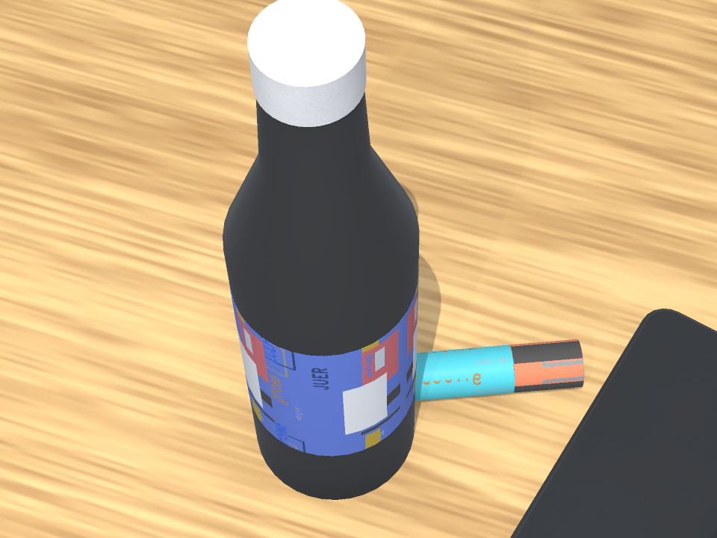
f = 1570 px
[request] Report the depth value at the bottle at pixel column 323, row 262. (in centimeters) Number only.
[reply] 45
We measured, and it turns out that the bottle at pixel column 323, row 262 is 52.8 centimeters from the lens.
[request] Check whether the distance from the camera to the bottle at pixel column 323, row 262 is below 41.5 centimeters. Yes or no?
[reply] No
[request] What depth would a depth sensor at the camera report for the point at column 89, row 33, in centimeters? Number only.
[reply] 81.8
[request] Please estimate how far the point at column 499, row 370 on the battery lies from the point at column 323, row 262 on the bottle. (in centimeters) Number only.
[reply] 18.5
